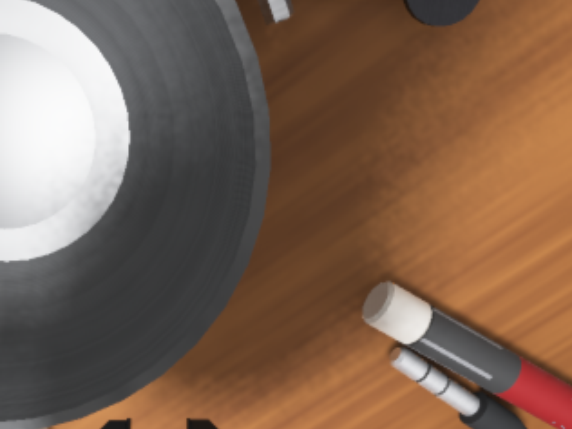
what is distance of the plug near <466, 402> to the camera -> About 0.212 m
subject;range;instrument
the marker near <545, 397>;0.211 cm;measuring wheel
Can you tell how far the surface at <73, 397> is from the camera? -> About 0.157 m
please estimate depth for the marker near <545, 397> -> About 0.211 m, going by the photo. Is 0.211 cm a typo?
